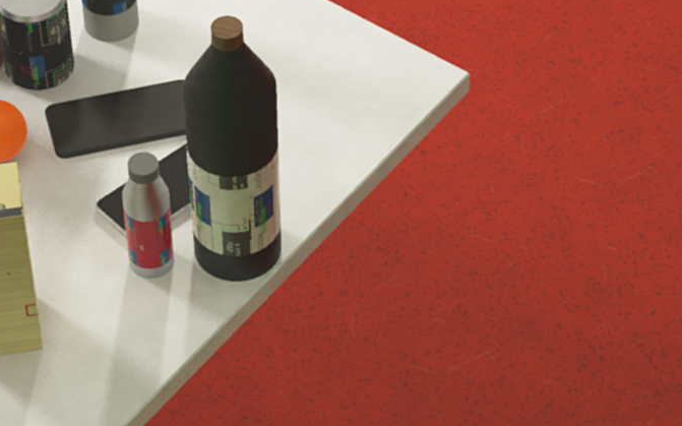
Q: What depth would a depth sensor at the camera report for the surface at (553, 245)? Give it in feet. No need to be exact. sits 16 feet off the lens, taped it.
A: 16
